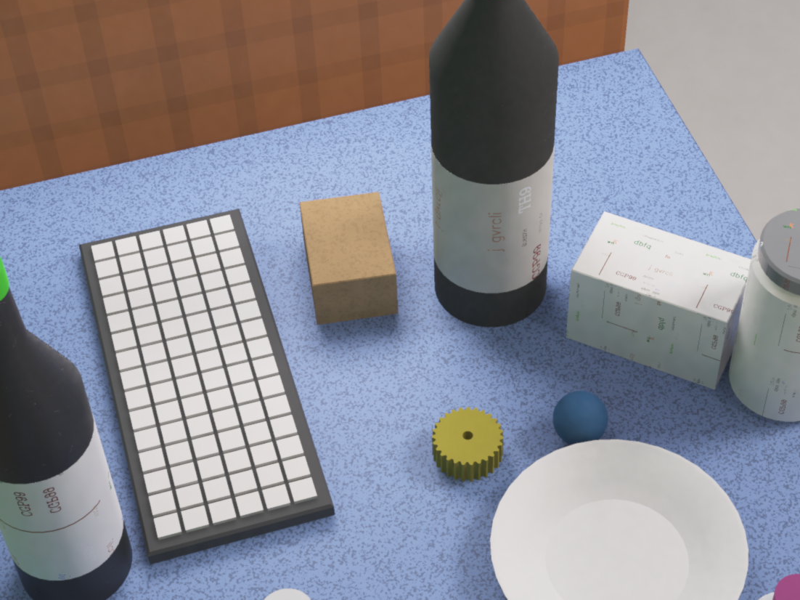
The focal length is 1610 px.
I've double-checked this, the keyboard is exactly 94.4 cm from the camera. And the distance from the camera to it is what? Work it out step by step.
Distance from the camera ≈ 94.4 cm, as given
No estimate is needed, so the answer is 94.4 cm.
